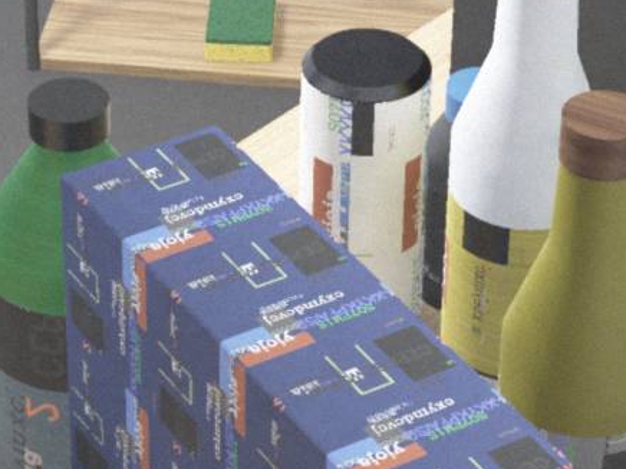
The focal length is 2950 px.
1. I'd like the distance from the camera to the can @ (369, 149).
The z-distance from the camera to the can @ (369, 149) is 118 cm.
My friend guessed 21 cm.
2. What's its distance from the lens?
The range from the camera to the can @ (369, 149) is 118 cm.
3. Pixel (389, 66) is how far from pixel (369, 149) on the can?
A straight line from pixel (369, 149) on the can to pixel (389, 66) would be 3 cm long.
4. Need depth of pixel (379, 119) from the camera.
Seen from the camera, pixel (379, 119) lies at a depth of 118 cm.
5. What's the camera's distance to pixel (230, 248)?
The camera sees pixel (230, 248) at a depth of 87 cm.
